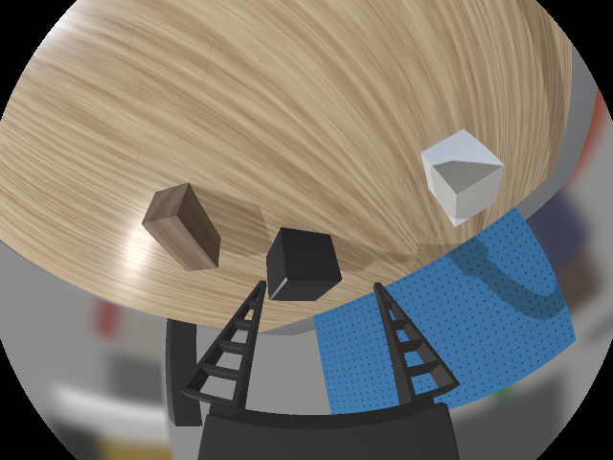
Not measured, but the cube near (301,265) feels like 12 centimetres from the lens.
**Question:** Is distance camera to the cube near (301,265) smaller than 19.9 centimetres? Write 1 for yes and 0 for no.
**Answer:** 1

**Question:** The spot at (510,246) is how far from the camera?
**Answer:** 36 centimetres

